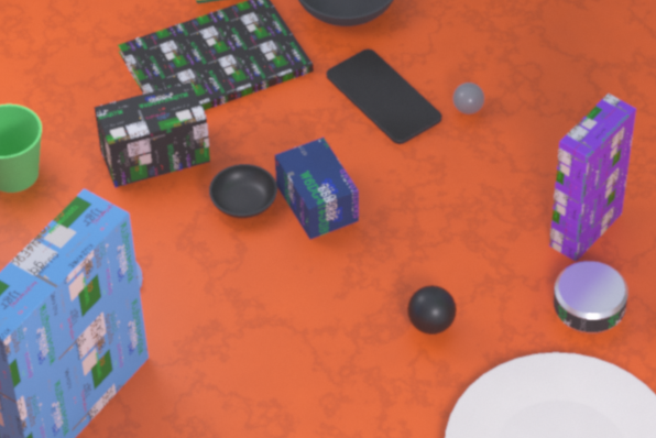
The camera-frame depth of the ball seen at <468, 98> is 269 cm.
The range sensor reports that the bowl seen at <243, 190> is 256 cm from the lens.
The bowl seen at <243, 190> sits 256 cm from the camera.
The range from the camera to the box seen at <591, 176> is 239 cm.
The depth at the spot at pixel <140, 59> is 269 cm.
